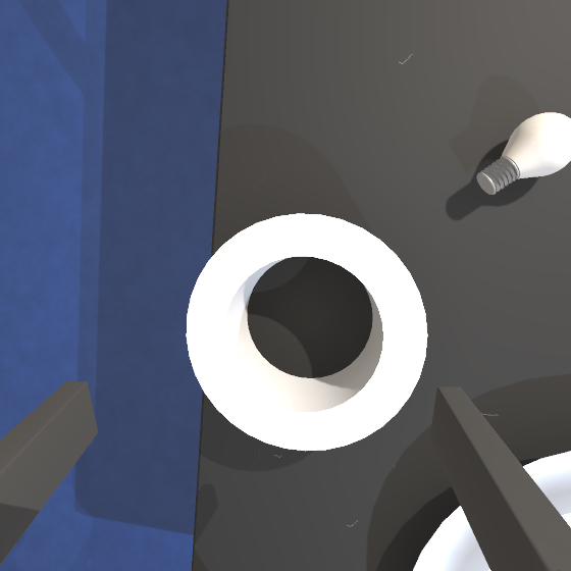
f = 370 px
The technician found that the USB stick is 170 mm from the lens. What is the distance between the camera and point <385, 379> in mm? About 175 mm.
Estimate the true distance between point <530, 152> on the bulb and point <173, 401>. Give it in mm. I'd say 1093 mm.
